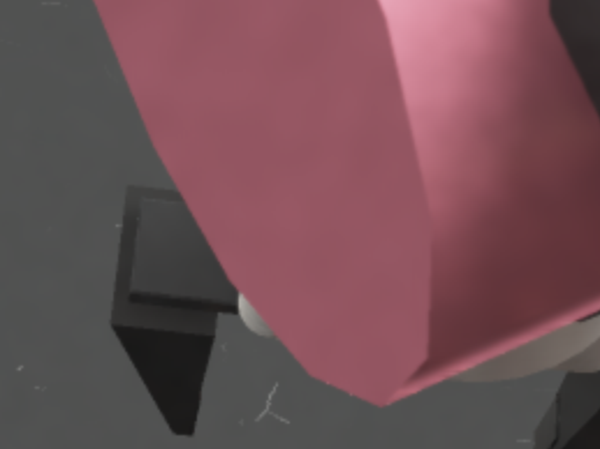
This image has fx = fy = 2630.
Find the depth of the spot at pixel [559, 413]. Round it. I'd estimate 57 cm.
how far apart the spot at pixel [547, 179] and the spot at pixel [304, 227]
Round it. About 5 cm.
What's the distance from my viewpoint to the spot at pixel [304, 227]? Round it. 33 cm.
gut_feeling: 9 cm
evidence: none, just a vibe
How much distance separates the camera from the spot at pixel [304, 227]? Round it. 33 cm or so.
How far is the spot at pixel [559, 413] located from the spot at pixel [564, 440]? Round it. Somewhere around 1 cm.
